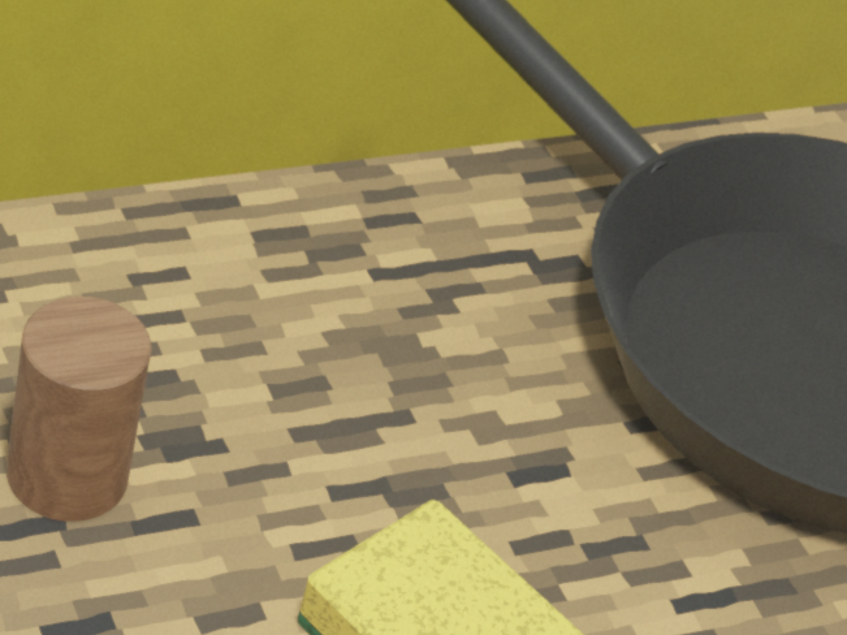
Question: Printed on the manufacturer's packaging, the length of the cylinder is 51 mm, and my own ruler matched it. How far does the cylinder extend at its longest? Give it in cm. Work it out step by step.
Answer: Physical size ~ 5.1 cm (from the question)
Answer: 5.1 cm
